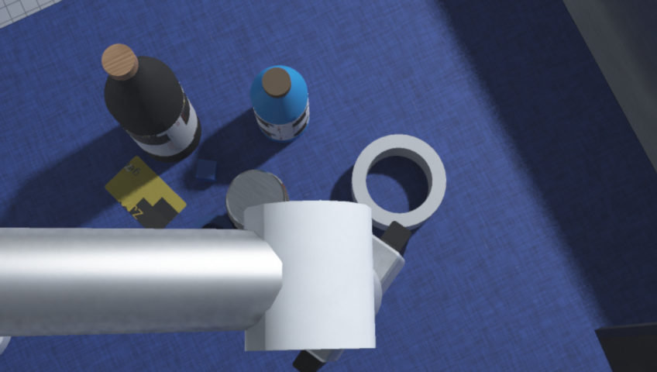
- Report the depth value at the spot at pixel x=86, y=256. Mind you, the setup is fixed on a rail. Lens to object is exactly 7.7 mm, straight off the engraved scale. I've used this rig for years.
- About 566 mm, going by the photo. Is 7.7 mm a typo?
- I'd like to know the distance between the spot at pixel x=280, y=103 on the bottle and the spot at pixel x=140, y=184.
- Straight line: 229 mm.
